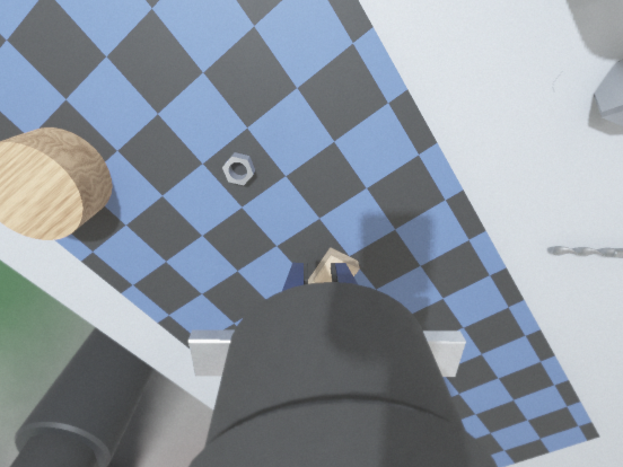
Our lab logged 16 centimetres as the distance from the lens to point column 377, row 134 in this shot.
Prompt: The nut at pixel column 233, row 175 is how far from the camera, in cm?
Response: 16.5

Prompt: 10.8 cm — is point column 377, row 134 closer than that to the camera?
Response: Nope

